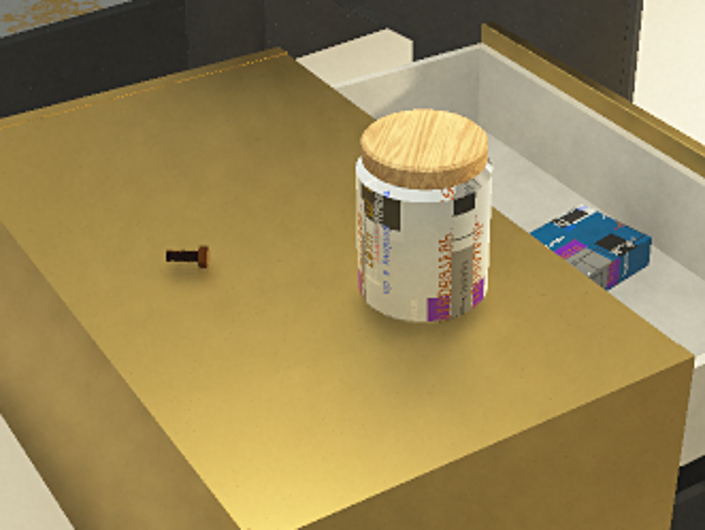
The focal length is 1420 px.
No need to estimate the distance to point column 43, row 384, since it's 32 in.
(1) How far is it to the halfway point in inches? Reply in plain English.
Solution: That comes to 16 in.
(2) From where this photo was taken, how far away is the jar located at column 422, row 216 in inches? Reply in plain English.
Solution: Depth: 25.8 in.
